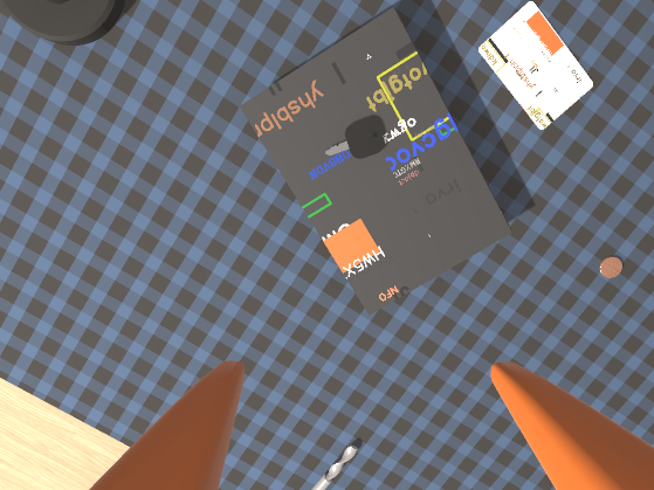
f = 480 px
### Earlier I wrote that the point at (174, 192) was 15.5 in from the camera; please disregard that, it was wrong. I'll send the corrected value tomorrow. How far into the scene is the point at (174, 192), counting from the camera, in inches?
15.6

